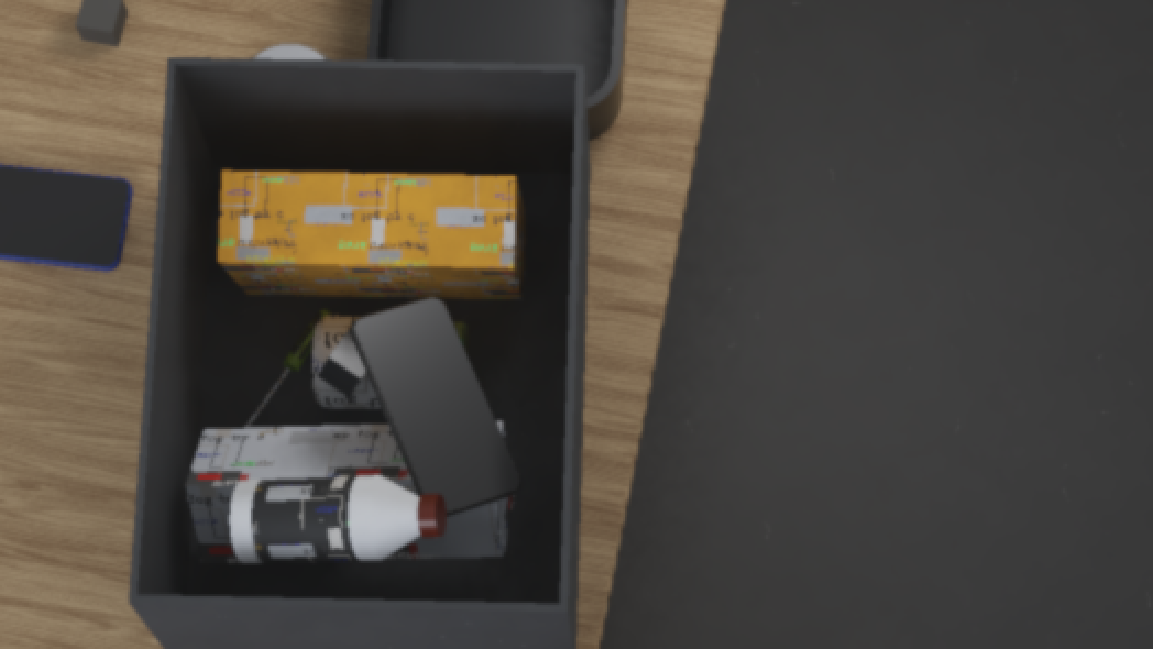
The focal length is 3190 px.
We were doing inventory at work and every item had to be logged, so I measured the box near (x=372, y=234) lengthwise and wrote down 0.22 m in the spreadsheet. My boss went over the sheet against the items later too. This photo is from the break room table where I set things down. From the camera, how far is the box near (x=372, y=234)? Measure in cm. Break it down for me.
True size: about 22.0 cm (given)
Endpoints: (221, 232), (524, 238)
Size in pixels = sqrt((524 - 221)^2 + (238 - 232)^2) = 303 px
Depth = focal length * true size / size in pixels = 3190 * 22.0 / 303 = 231.6 cm
